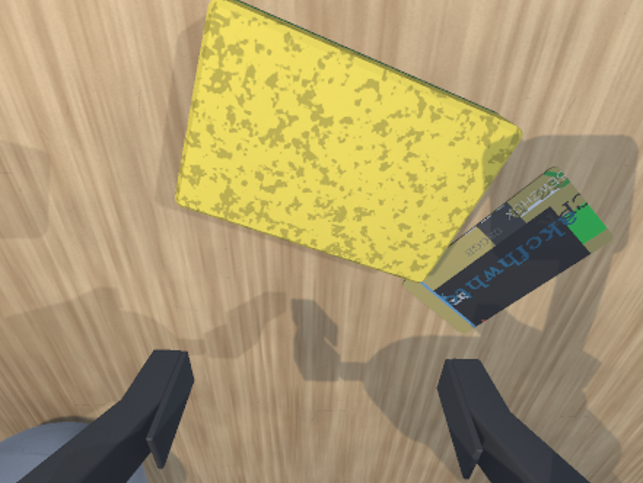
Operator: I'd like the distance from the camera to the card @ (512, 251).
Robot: It's about 18.8 centimeters away.
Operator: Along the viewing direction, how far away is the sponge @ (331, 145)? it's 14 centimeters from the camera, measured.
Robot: It's 14 centimeters.
